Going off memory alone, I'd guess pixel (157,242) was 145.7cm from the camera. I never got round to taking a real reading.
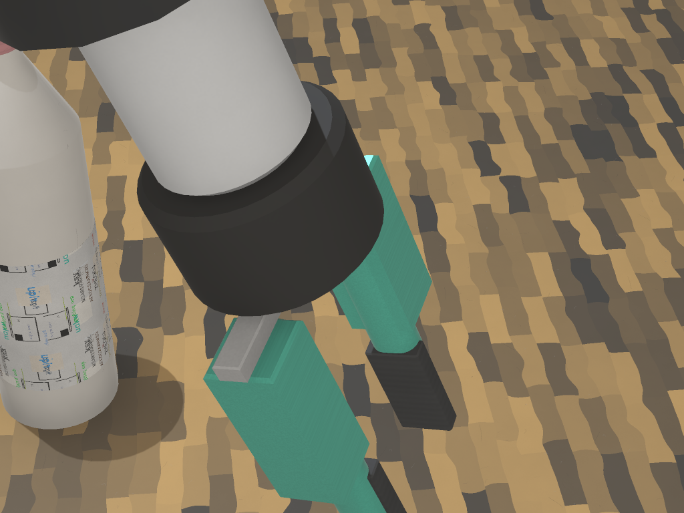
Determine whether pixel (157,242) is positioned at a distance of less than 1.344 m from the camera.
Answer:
yes
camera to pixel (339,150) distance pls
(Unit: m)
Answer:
0.299 m
